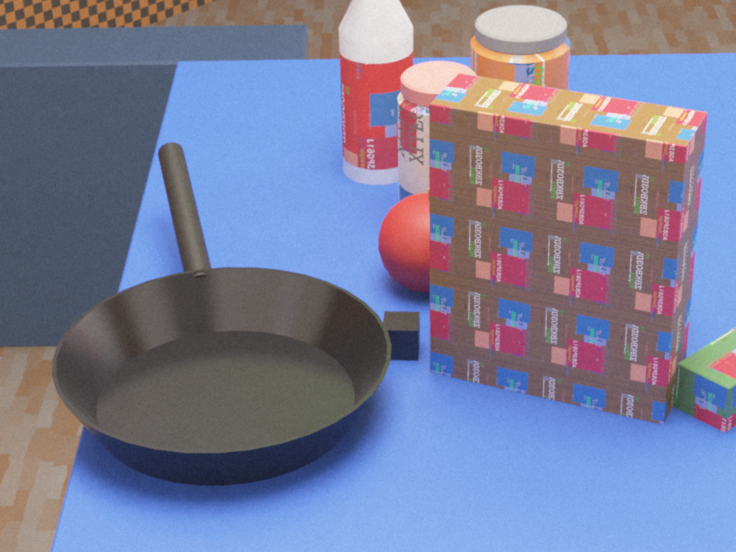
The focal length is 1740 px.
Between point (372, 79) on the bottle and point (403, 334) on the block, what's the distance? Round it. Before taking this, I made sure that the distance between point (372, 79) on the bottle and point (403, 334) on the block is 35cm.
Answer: 35cm.
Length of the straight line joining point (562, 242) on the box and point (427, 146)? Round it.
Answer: ~30cm.
